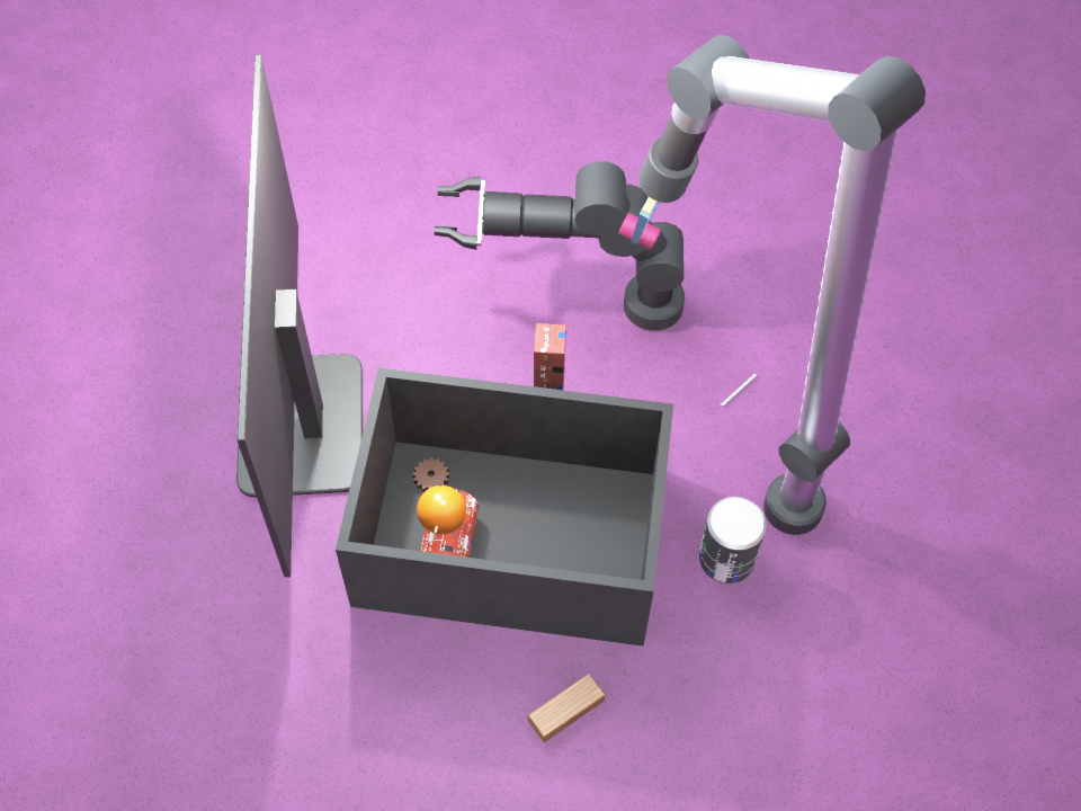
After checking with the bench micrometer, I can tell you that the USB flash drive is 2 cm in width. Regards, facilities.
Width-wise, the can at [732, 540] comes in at 7 cm.
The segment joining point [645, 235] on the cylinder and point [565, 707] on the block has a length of 59 cm.
